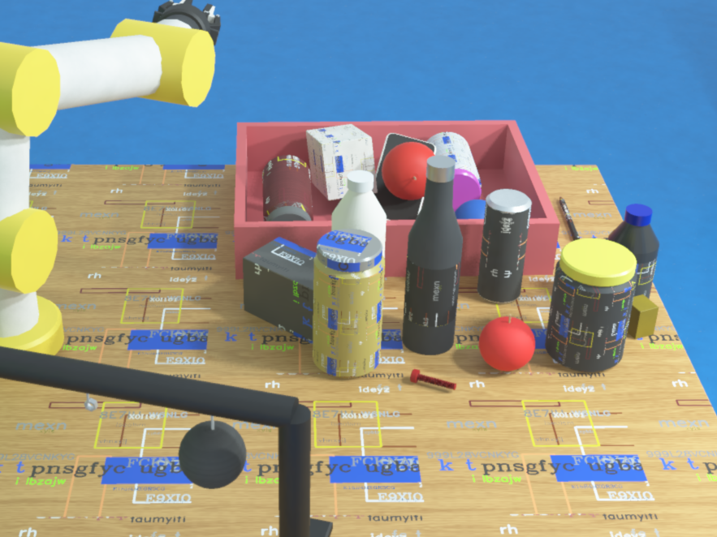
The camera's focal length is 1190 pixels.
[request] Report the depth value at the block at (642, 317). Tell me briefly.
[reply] The z-distance from the camera to the block at (642, 317) is 1386 millimetres.
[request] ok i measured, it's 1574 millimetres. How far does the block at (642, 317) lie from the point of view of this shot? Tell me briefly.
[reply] The z-distance from the camera to the block at (642, 317) is 1574 millimetres.
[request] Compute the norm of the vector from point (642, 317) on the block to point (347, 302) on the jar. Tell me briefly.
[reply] From point (642, 317) on the block to point (347, 302) on the jar it is 411 millimetres.
